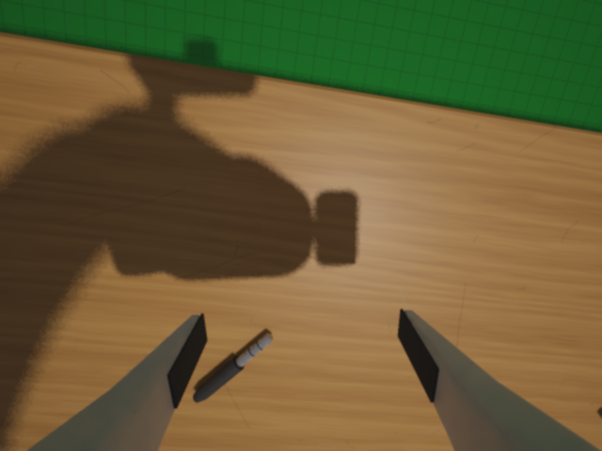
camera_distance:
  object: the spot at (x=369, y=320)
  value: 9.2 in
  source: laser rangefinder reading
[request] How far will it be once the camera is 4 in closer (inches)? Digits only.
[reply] 5.2
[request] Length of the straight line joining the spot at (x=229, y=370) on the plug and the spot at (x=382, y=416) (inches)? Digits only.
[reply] 6
